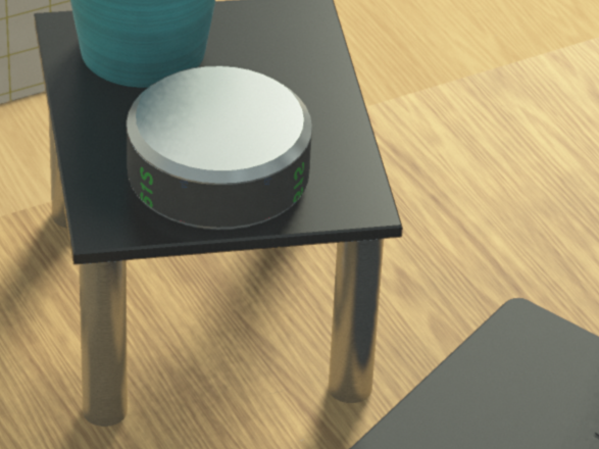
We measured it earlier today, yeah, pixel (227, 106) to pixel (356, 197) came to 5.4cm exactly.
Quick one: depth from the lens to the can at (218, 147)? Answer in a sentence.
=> The camera is 87.8cm from the can at (218, 147).
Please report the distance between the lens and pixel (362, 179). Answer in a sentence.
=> It's 90.9cm away.
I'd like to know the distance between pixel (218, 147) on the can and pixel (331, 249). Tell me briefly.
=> 14.6cm
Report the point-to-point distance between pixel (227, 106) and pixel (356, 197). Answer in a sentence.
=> It's 5.4cm.
